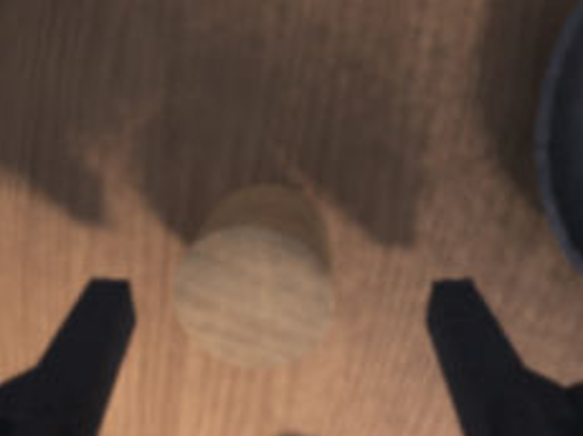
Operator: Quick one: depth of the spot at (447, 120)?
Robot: 12.1 centimeters.
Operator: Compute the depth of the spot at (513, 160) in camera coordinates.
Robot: 12.4 centimeters.
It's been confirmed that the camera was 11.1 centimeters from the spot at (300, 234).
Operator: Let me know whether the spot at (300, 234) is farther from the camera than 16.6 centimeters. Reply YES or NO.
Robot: NO.
